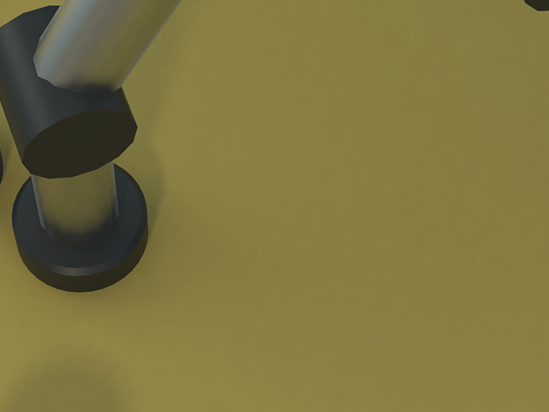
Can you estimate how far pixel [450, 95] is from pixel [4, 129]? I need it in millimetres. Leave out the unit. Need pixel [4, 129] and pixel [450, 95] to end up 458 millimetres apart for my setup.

332

